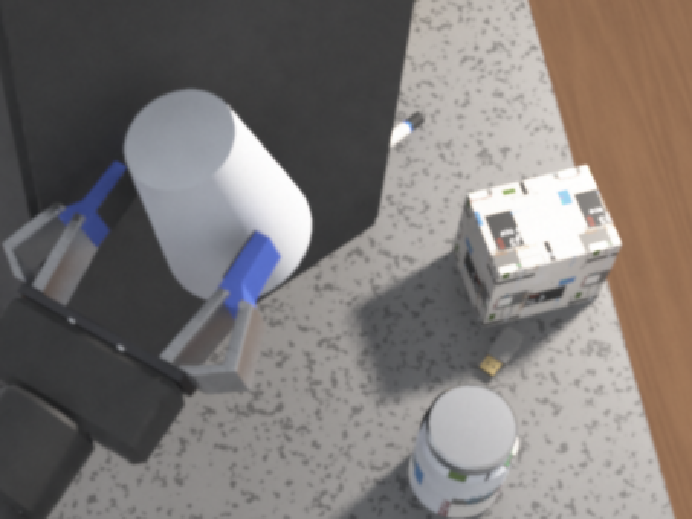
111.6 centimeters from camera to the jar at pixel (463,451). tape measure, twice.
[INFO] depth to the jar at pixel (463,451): 111.6 centimeters
